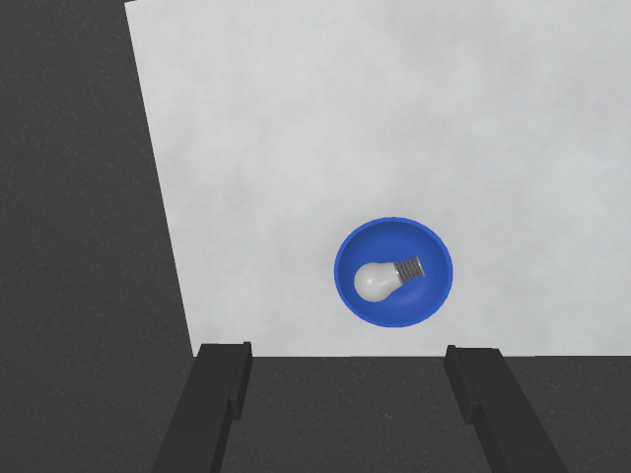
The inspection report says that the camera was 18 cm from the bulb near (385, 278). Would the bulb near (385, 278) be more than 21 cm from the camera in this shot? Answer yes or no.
no

